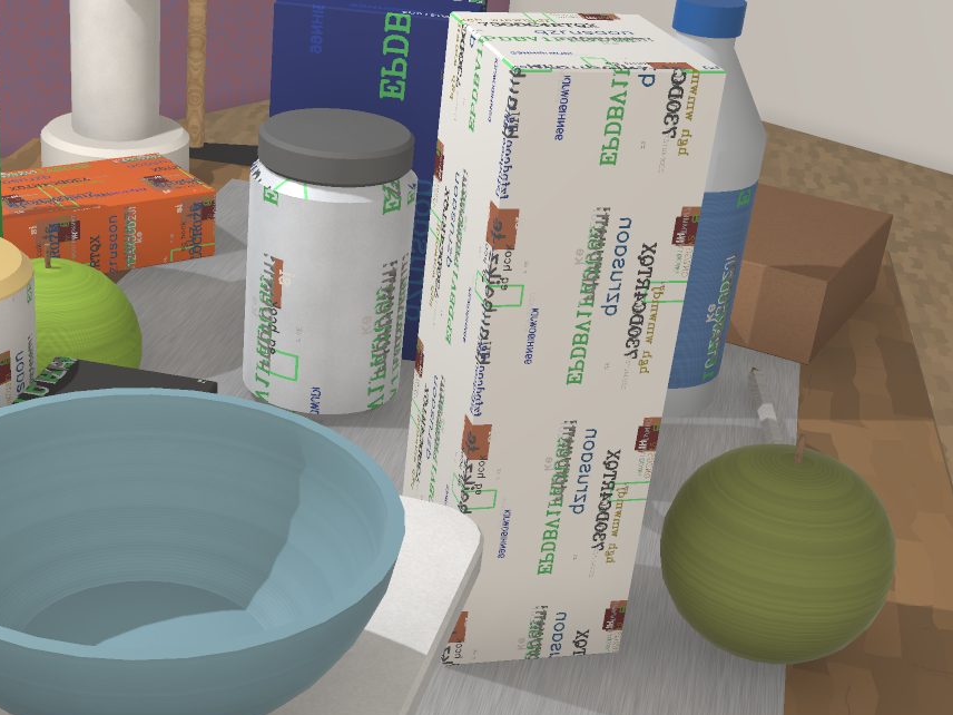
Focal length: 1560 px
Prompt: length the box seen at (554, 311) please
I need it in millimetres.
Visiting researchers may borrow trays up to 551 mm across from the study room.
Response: about 221 mm

